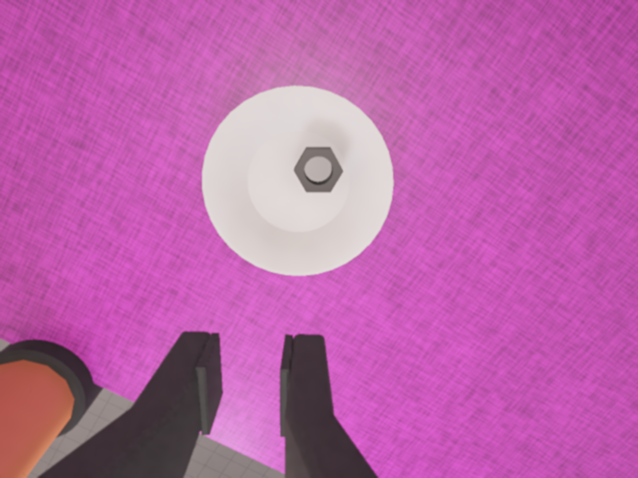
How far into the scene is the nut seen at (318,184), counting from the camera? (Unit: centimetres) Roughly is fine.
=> 33
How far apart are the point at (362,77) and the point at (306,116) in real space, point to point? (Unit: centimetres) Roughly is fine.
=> 5
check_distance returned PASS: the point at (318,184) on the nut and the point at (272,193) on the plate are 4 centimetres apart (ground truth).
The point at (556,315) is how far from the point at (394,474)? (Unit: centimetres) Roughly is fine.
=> 22
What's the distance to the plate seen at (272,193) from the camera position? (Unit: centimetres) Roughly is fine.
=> 35
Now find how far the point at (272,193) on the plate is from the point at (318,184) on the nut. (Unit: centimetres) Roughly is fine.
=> 4
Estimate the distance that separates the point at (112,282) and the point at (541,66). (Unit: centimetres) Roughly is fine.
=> 38
